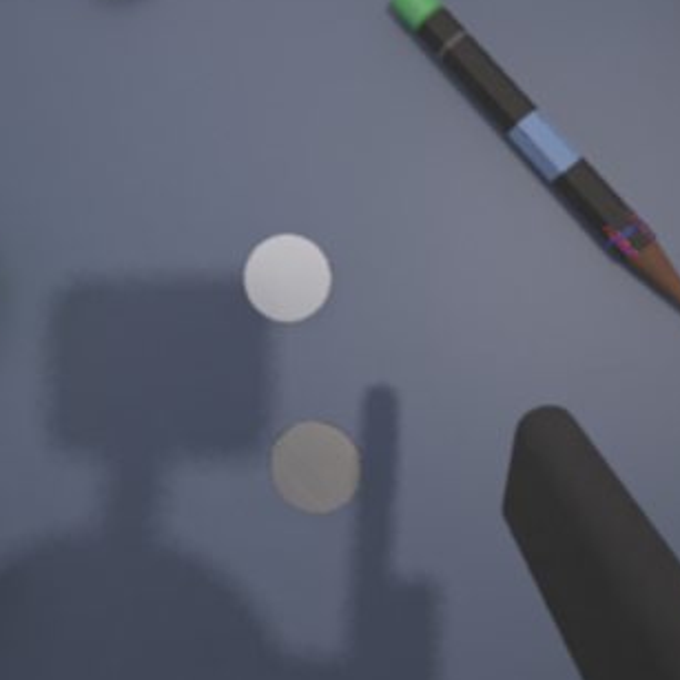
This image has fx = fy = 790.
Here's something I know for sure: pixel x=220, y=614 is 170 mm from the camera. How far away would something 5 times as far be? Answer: That comes to 850 mm.
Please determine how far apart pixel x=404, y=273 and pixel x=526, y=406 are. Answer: 35 mm
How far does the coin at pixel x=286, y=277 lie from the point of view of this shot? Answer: That's 164 mm.
